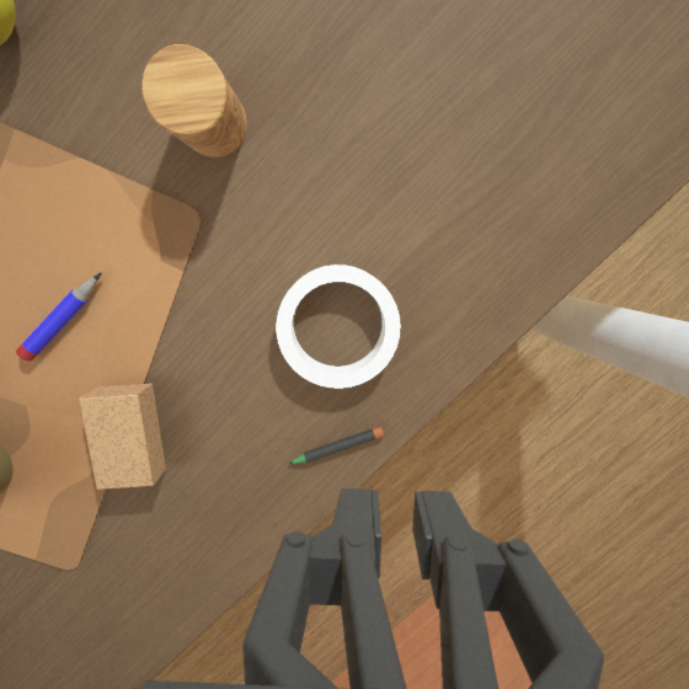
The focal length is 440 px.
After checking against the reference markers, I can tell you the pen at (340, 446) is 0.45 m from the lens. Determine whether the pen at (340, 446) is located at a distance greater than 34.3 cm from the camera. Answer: yes
